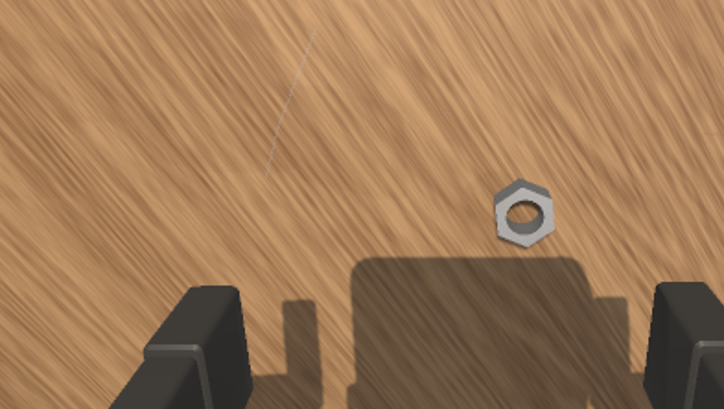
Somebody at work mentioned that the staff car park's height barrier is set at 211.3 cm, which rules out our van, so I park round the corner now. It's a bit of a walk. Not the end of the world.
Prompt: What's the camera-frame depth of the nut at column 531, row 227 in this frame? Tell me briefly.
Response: Around 13.8 cm.

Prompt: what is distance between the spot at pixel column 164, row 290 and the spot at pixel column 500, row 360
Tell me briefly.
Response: Roughly 8.8 cm.

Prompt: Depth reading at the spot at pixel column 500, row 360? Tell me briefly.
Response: About 15.6 cm from the camera.

